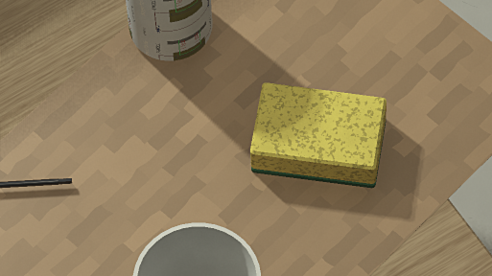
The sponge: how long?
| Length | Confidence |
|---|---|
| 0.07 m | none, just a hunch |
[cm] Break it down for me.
Distance from the camera ~ 246.5 cm
Endpoints: (254, 126), (381, 143)
Apparent size = sqrt((381 - 254)**2 + (143 - 126)**2) = 128 px
Focal length ~ 3360 px
Real size = distance from the camera * apparent size / focal length = 246.5 * 128 / 3360 = 9.4 cm
